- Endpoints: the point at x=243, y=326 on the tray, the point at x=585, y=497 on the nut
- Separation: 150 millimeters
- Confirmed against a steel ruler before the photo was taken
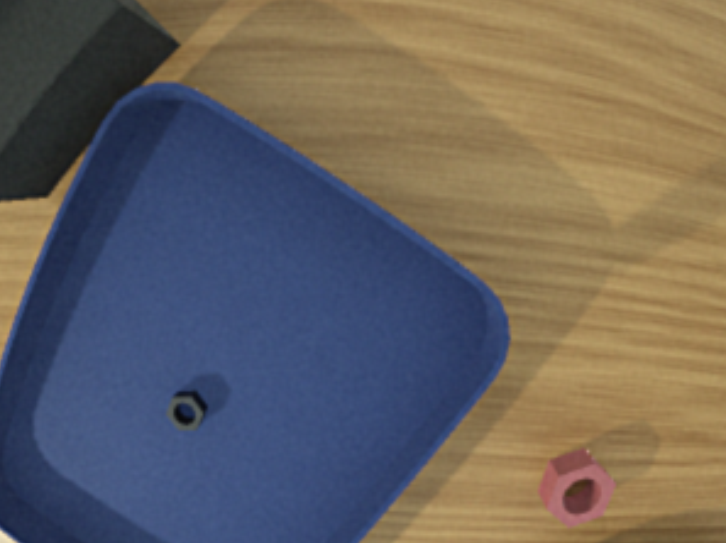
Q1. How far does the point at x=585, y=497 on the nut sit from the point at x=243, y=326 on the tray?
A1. It comes to 150 millimeters.

